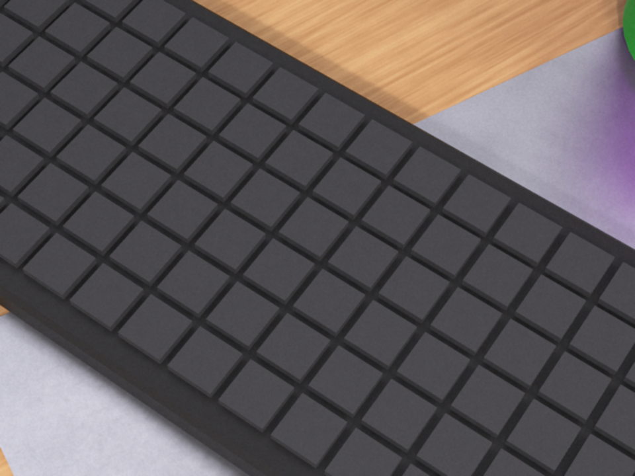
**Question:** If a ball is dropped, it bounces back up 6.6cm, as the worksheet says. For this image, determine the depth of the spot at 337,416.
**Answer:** 36.5cm

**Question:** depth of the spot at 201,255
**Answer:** 39.5cm

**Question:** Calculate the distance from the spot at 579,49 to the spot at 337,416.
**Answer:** 17.8cm

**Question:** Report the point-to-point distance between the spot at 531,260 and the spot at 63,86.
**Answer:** 16.7cm

